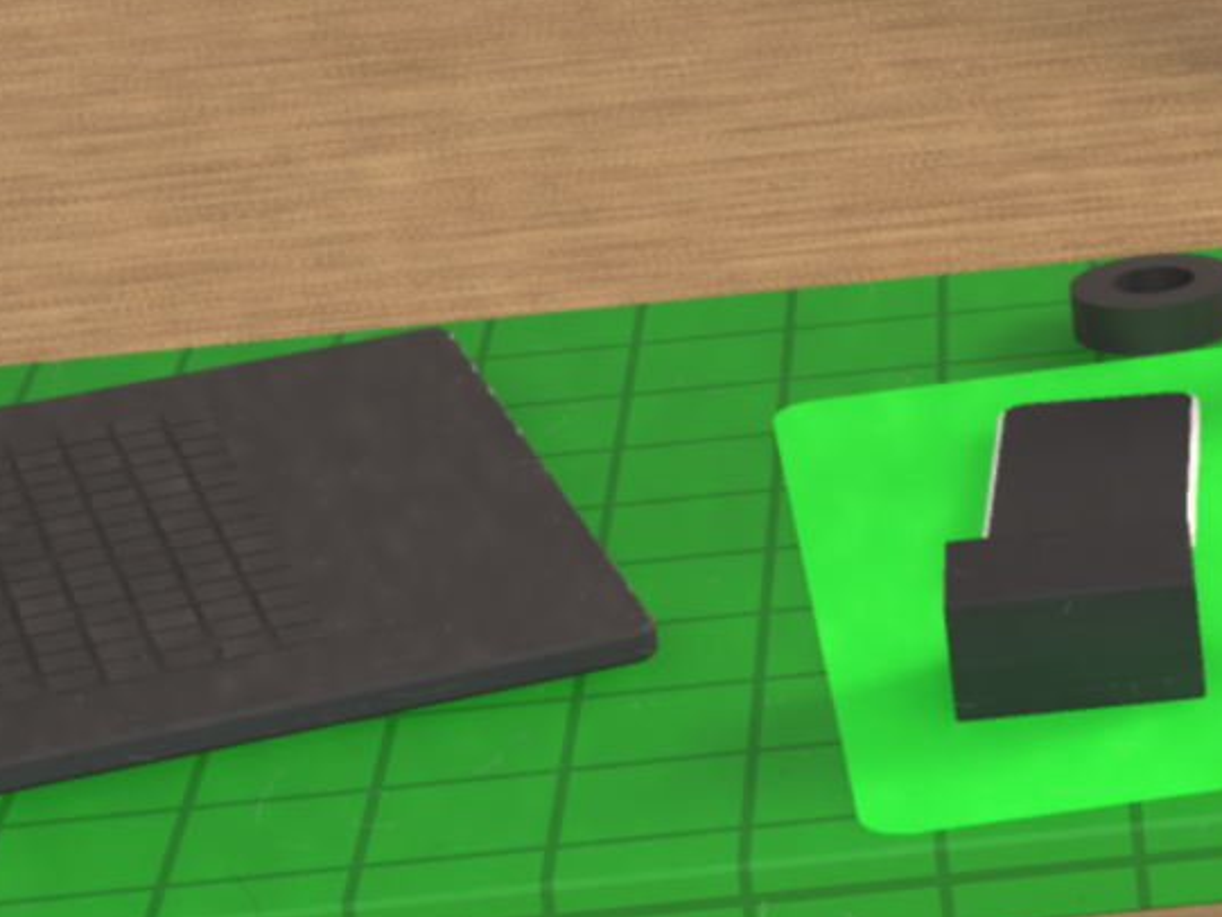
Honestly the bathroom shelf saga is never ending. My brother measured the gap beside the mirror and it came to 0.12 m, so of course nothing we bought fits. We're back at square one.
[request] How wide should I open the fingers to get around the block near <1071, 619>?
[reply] Around 0.08 m, I'd say.
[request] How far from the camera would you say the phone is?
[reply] 1.93 m from the camera.
